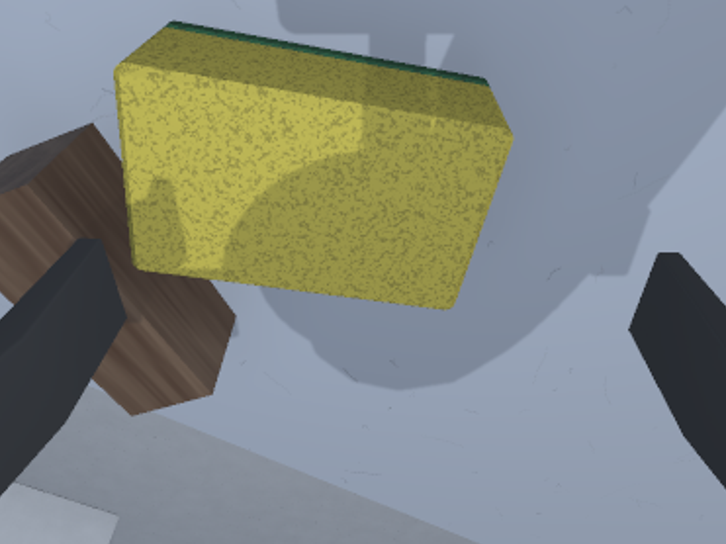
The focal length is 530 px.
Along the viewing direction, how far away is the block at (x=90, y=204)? Approximately 159 millimetres.
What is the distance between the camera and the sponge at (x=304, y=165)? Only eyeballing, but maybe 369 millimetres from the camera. The sponge at (x=304, y=165) sits about 132 millimetres away.
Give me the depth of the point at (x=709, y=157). Roughly 170 millimetres from the viewpoint.
